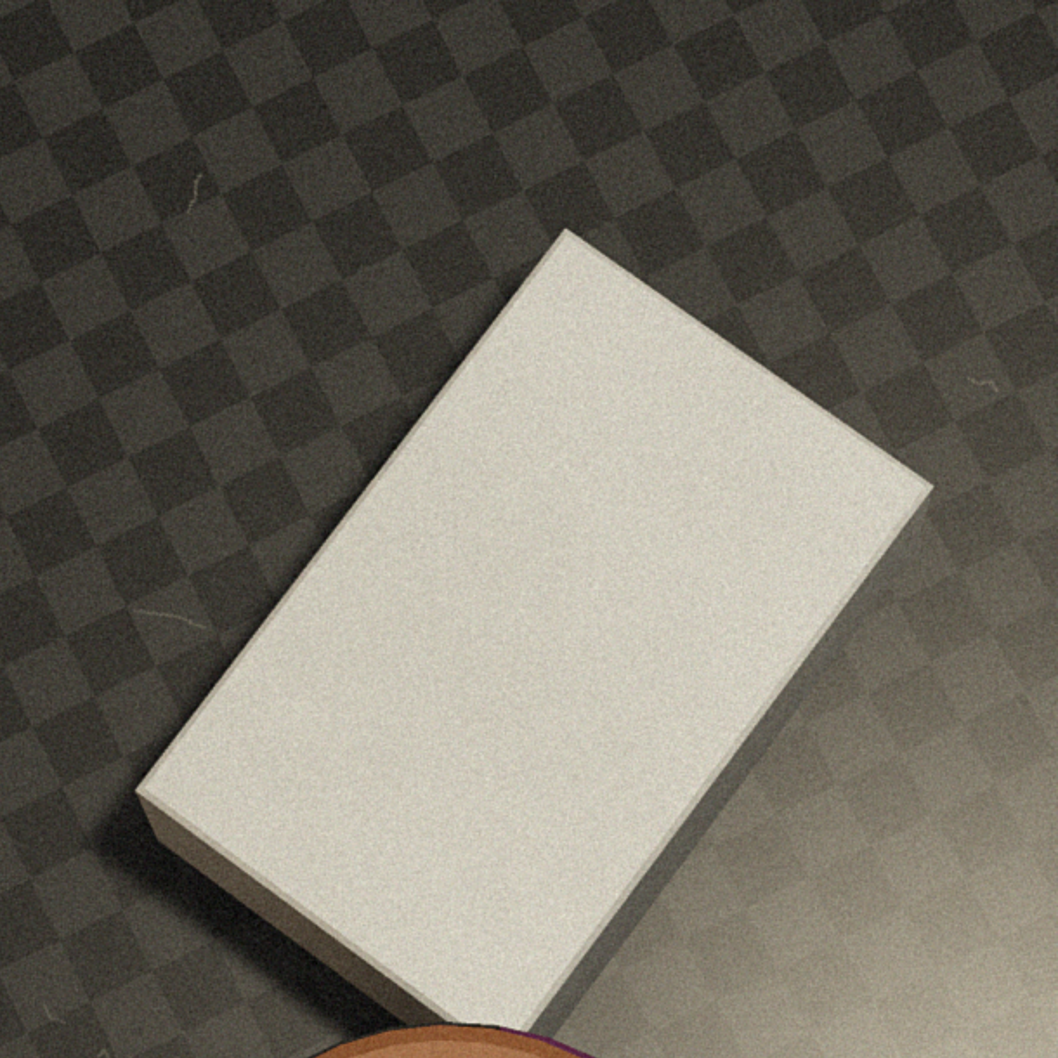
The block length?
roughly 3.8 inches
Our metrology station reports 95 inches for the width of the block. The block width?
I think there's been a mix-up: it looks like 2.5 inches, not 95 inches.
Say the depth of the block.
roughly 26.1 inches
